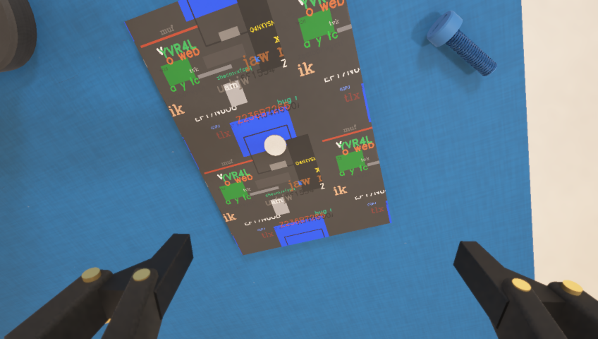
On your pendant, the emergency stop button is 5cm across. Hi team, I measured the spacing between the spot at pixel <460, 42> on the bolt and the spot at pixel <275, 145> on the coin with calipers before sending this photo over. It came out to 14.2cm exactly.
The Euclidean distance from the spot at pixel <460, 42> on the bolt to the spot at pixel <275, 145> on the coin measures 14.2cm.
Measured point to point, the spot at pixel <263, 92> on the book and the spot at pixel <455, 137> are 15.6cm apart.
